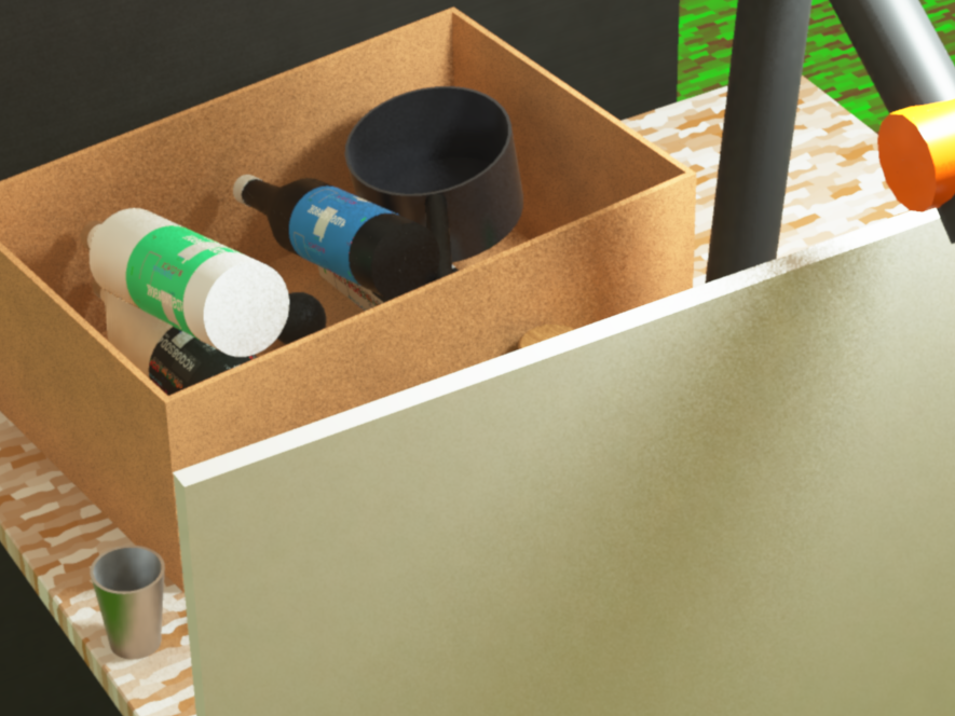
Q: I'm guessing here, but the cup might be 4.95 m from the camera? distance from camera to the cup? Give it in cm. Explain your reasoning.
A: Actual span ≈ 5.6 cm
Endpoints: (98, 602), (162, 602)
Span in the image = 162 - 98 = 64 px
Focal length ≈ 3140 px
Depth = focal length · actual span / span in the image = 3140 · 5.6 / 64 = 274.8 cm
